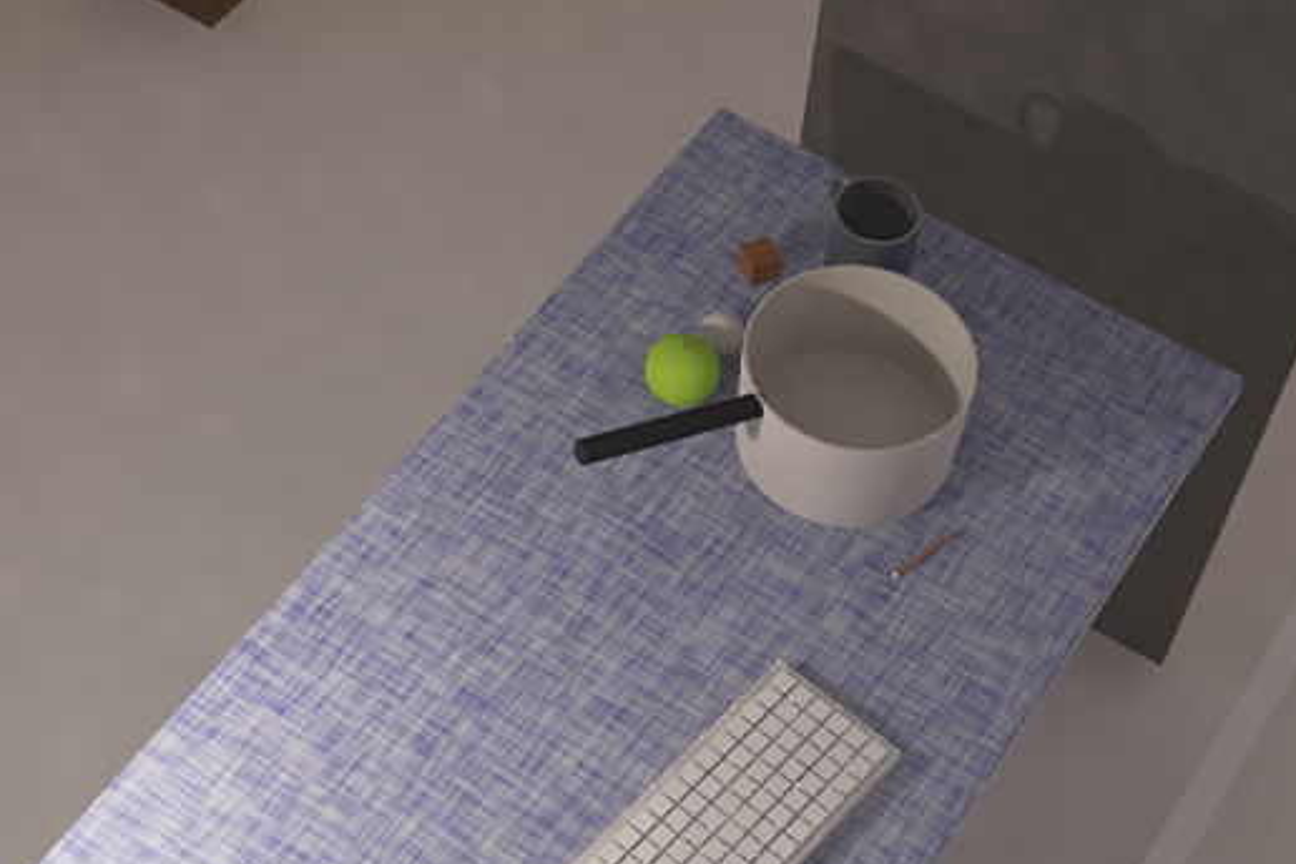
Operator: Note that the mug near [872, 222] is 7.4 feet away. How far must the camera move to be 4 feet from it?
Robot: That would be 3.4 feet.
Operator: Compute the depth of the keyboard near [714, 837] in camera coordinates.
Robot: 6.2 feet from the camera.
